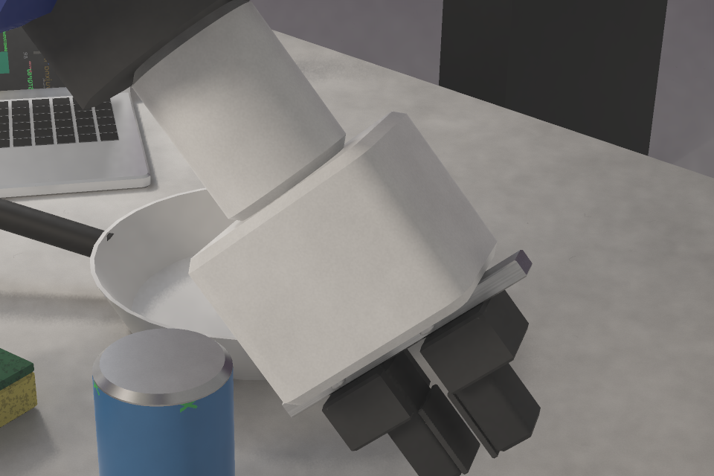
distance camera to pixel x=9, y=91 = 134.3cm
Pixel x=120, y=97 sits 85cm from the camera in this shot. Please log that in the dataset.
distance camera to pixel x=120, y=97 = 85cm
